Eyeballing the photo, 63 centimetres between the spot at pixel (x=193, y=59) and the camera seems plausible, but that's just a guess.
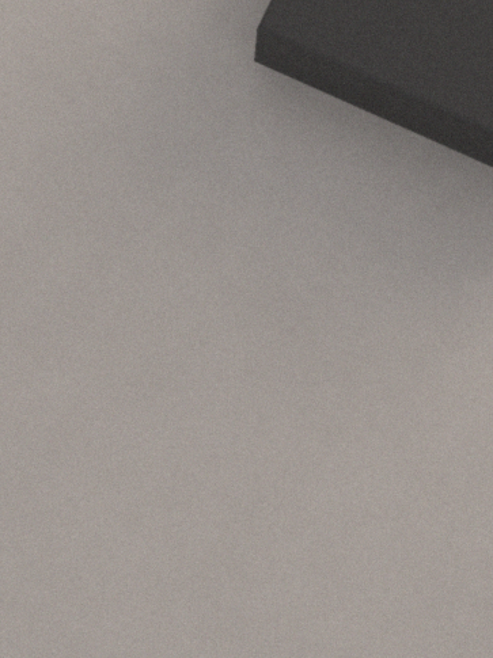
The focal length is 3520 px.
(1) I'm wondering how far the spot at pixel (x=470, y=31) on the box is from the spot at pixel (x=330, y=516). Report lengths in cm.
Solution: 10.9 centimetres
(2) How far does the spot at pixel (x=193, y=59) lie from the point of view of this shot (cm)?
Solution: 78.1 centimetres
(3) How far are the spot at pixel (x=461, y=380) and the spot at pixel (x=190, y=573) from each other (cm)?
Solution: 7.3 centimetres
